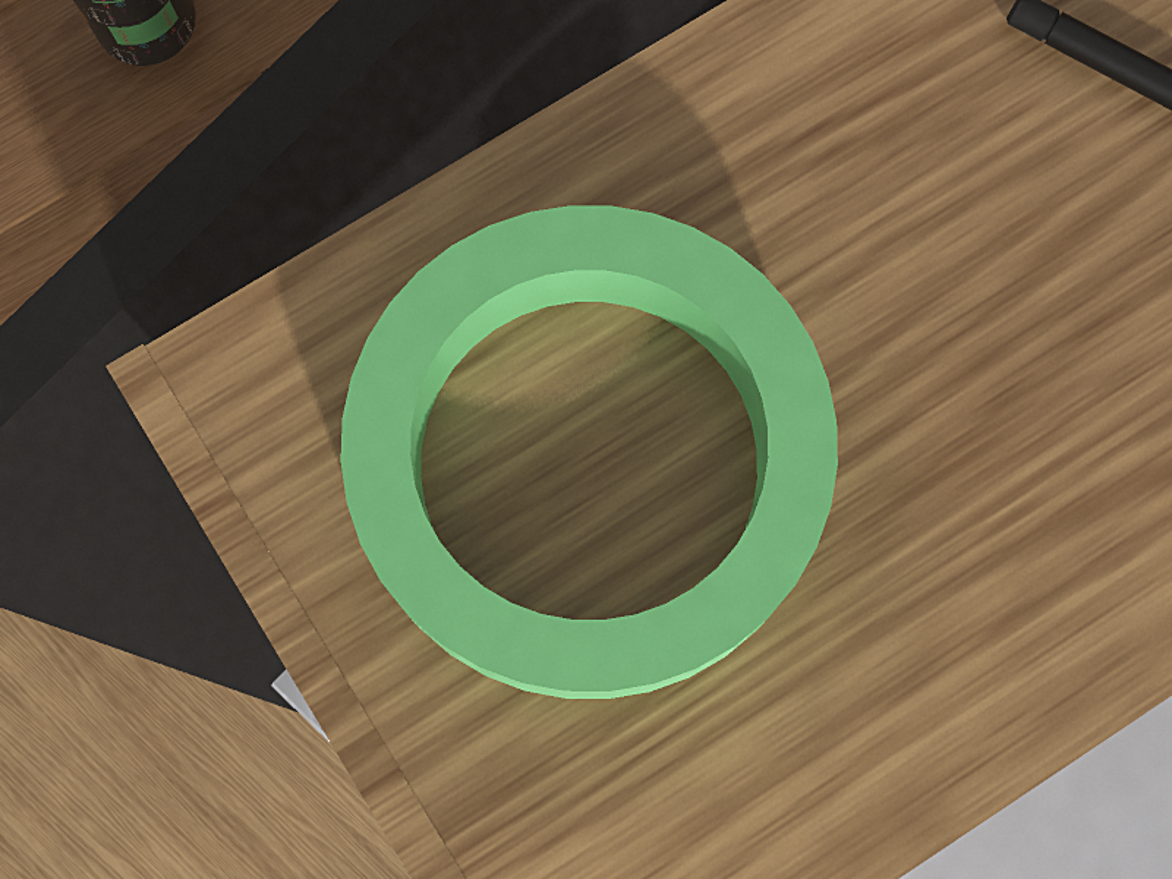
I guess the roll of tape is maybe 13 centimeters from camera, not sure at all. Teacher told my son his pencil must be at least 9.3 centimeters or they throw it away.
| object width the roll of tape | 10.5 centimeters |
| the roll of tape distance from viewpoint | 38.1 centimeters |
